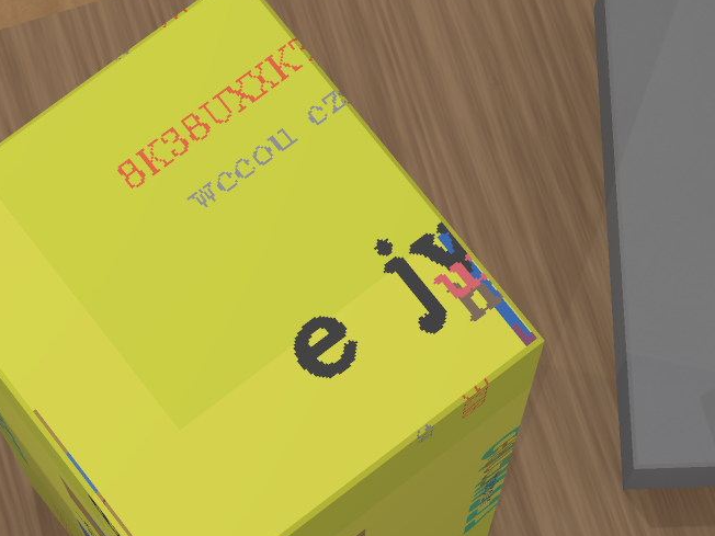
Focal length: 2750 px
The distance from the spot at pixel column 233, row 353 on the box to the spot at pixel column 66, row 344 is 2.4 cm.
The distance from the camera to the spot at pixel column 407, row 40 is 62.5 cm.
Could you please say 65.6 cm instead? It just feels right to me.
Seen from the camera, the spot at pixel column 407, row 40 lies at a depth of 62.5 cm.
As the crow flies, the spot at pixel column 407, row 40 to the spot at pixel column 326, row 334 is 23.3 cm.
